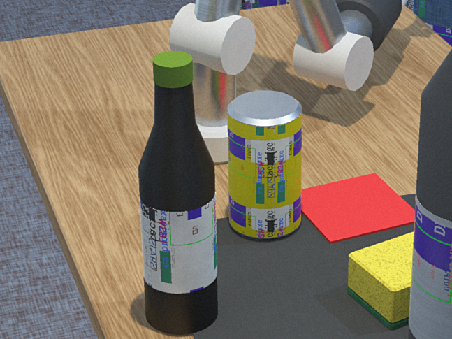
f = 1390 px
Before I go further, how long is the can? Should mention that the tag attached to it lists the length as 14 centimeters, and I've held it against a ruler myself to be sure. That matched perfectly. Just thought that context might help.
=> The span of the can along its longest direction is 14 centimeters.
